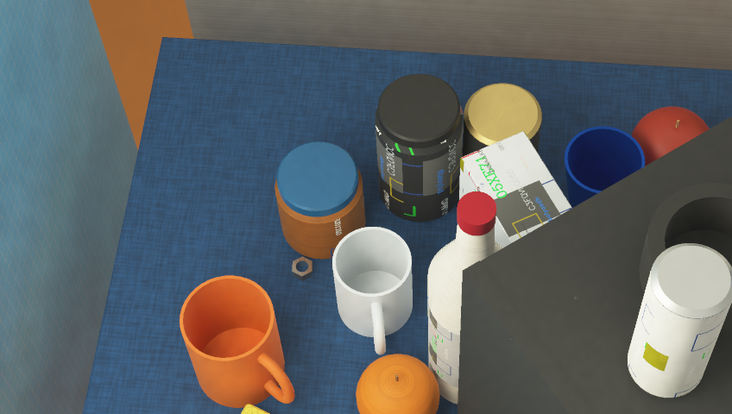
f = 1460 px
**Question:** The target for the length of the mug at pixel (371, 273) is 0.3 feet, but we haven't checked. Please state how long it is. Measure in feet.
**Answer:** 0.4 feet

